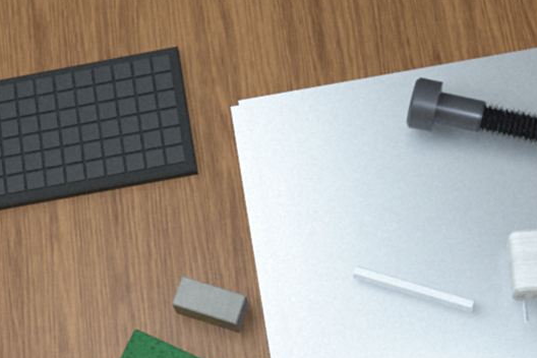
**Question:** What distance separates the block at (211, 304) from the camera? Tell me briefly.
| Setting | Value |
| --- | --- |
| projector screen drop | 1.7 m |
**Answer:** Depth: 1.123 m.

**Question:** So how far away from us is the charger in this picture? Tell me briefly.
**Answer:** Depth: 0.719 m.

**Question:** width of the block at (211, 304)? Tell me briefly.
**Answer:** 0.033 m or so.

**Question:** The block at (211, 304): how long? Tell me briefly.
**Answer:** Roughly 0.063 m at its longest.

